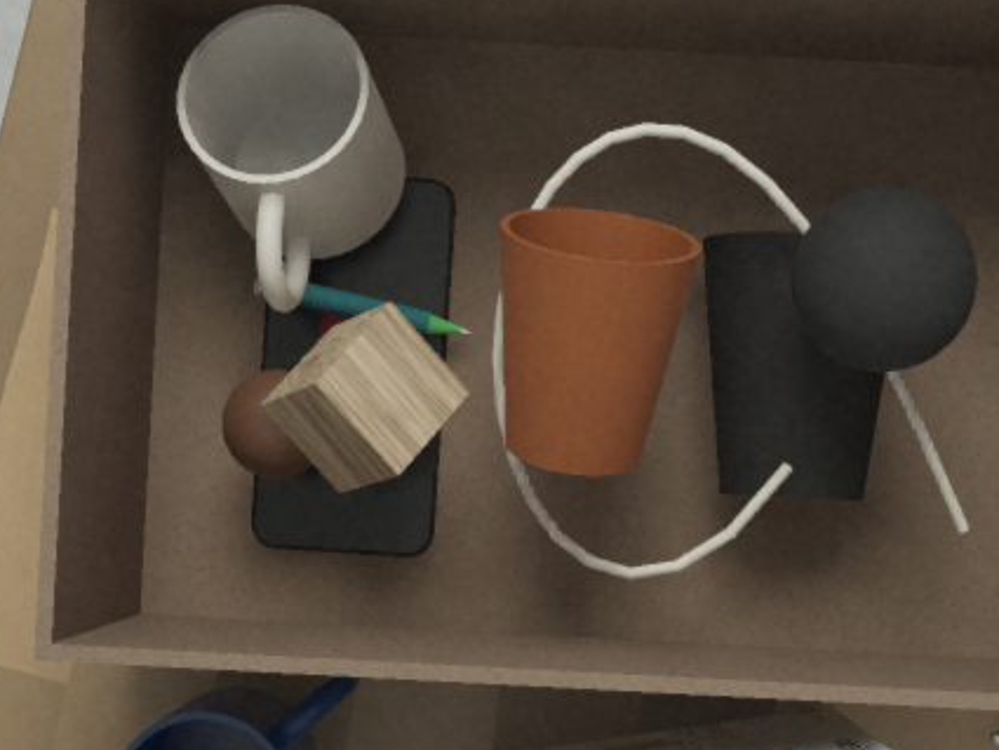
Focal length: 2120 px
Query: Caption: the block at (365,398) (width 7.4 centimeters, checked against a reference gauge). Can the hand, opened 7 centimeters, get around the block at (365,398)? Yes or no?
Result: No
